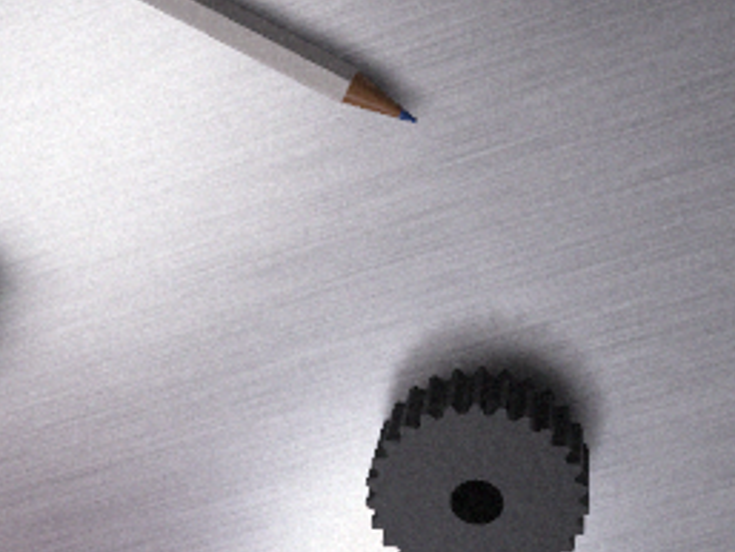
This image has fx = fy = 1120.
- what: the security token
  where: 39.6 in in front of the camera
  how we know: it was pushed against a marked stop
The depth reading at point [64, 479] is 12.3 in.
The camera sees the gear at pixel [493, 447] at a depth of 10.4 in.
